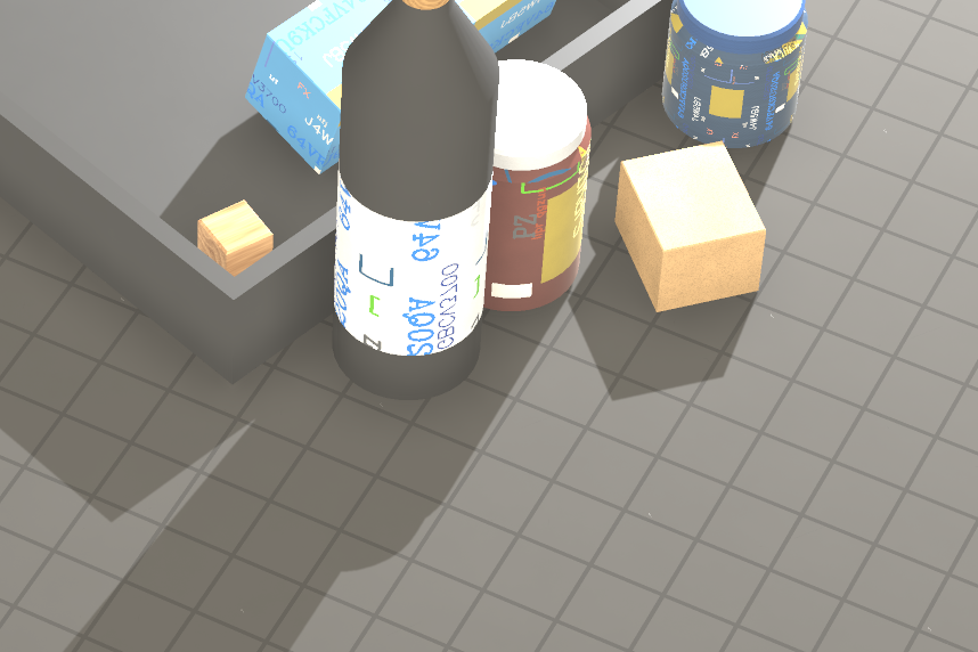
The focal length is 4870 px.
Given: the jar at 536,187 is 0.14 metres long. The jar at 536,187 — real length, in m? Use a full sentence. Along its longest axis, the jar at 536,187 measures 0.14 metres.
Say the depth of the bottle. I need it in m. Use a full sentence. In camera coordinates, the bottle has a depth of 2.55 metres.
